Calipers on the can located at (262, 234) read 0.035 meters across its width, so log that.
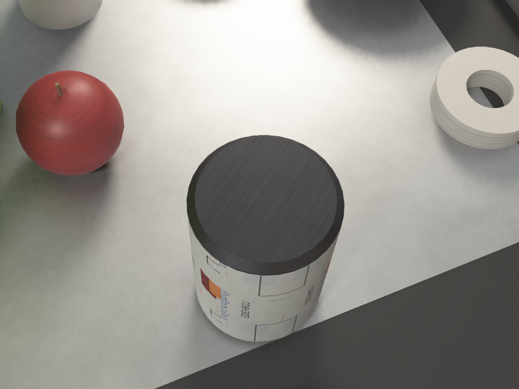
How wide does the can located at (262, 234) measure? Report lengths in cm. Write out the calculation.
True size = 3.5 cm (from the question)
There's nothing to calculate: the width is 3.5 cm.
